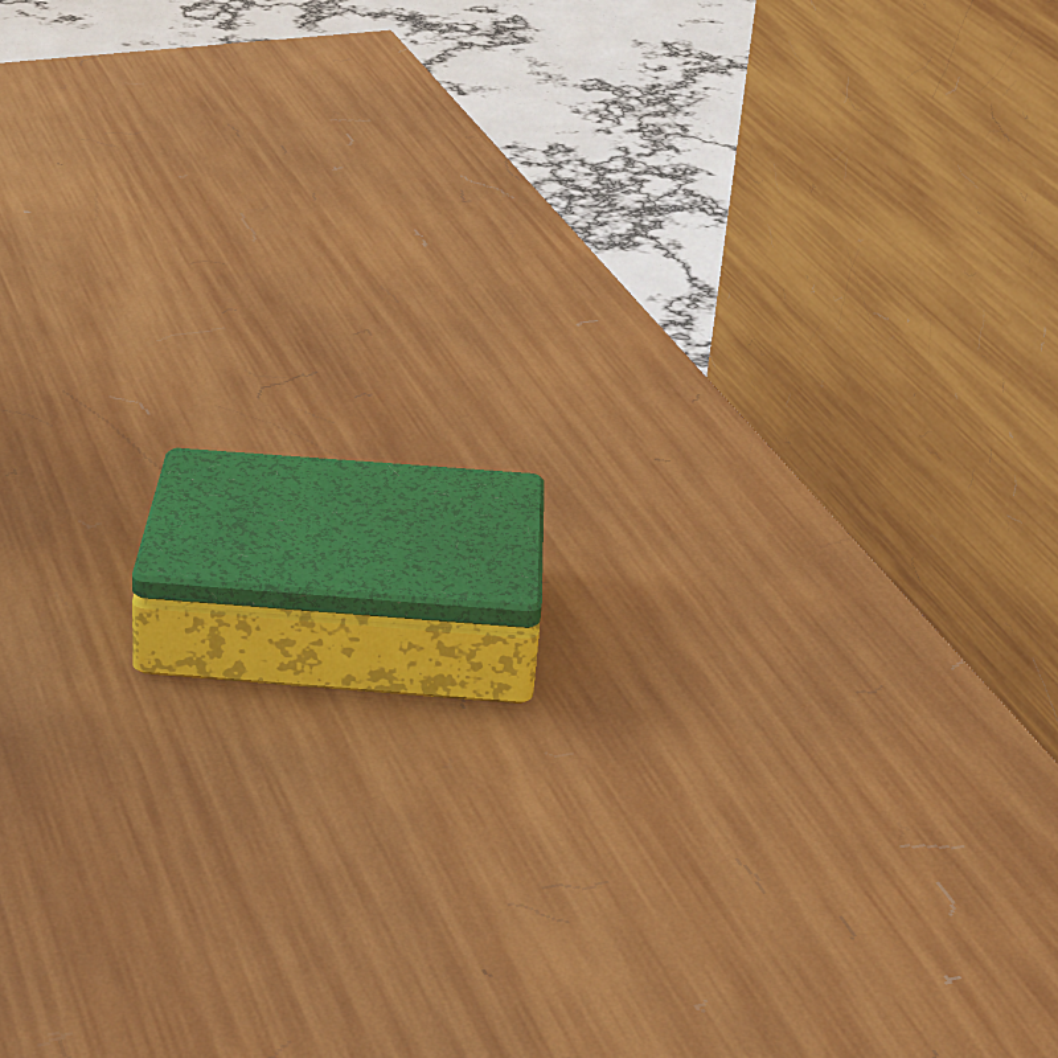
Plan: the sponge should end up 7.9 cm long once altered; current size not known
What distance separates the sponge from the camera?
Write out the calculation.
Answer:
True size ≈ 8.8 cm
Opposite edges: (136, 558), (541, 589)
Size in the image = √((541 − 136)² + (589 − 558)²) = 406 px
Focal length ≈ 2470 px
Distance from the camera = focal length × true size / size in the image = 2470 × 8.8 / 406 = 53.5 cm
